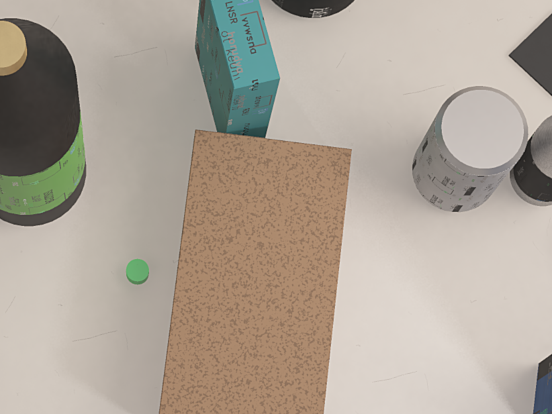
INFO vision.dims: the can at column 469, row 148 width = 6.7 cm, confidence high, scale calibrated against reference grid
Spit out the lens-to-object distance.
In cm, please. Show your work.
Actual size ≈ 6.7 cm, as given
Edges: (430, 127), (508, 171)
Size in pixels = √((508 - 430)² + (171 - 127)²) = 90 px
Focal length ≈ 1870 px
Distance from the camera = focal length × actual size / size in pixels = 1870 × 6.7 / 90 = 139.2 cm
